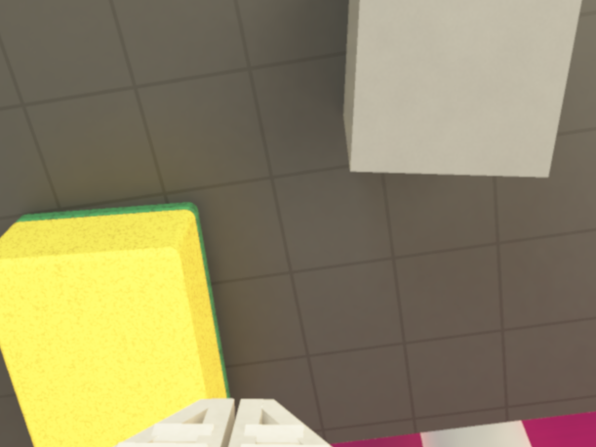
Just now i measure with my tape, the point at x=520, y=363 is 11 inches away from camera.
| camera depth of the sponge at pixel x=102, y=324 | 9 inches. |
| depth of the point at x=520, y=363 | 11 inches. |
